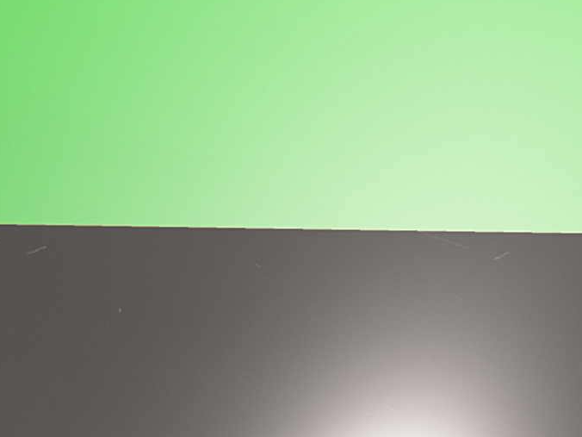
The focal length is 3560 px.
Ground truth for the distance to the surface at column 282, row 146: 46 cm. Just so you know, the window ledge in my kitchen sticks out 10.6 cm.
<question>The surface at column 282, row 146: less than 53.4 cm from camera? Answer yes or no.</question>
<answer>Yes</answer>
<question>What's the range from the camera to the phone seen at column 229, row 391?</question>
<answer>It's 38.3 cm away.</answer>
